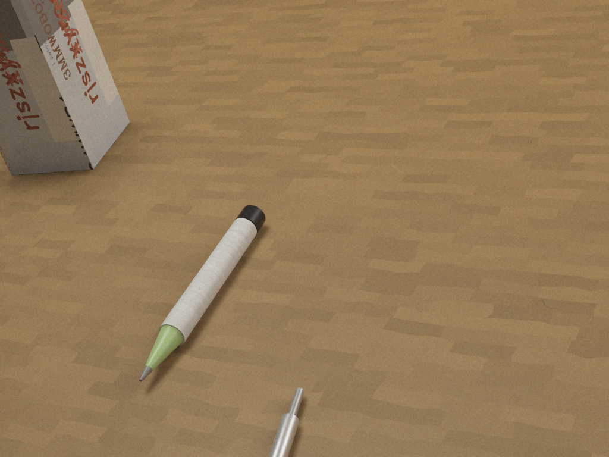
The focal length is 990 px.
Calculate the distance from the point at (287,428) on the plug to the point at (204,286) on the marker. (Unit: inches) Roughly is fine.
5 inches
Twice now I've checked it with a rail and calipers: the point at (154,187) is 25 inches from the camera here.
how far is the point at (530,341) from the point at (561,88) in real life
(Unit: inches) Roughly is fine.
9 inches
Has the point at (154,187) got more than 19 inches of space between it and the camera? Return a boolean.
True
